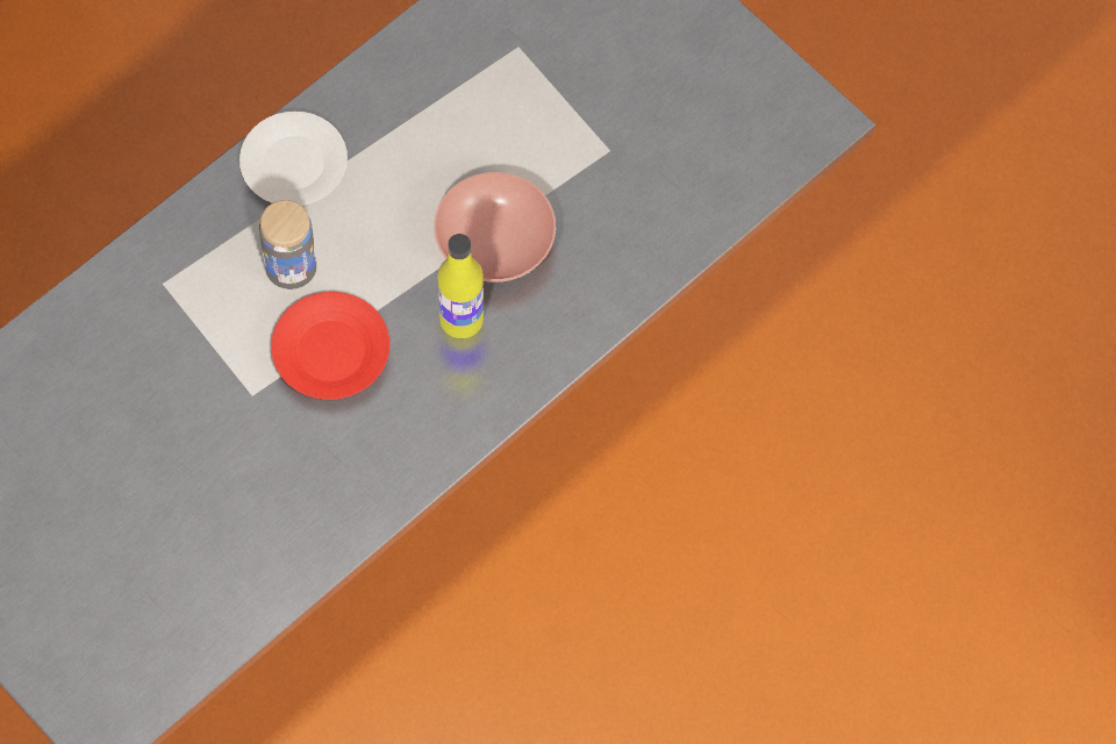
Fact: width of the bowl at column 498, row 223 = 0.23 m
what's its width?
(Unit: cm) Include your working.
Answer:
Actual size = 23.0 cm (as stated)
So the width is 23.0 cm.
